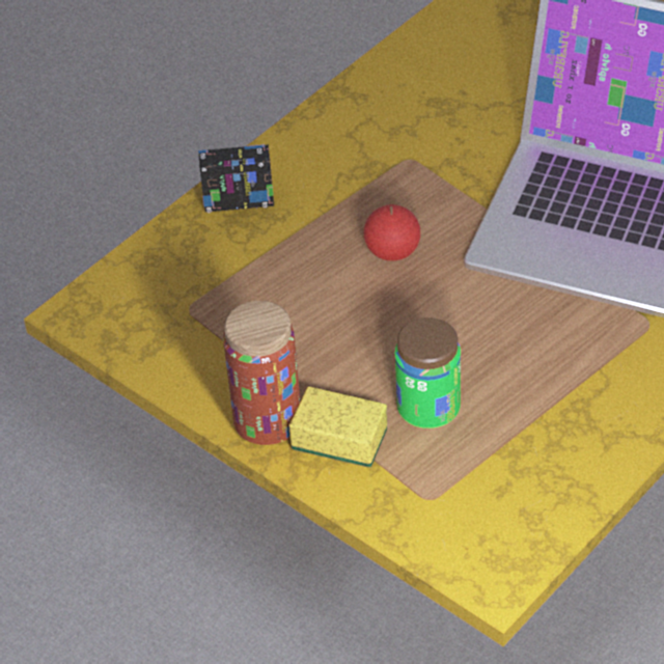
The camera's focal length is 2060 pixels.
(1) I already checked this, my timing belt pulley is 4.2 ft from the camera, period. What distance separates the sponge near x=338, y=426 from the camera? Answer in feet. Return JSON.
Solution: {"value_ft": 6.9}
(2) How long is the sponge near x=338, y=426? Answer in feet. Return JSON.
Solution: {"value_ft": 0.3}
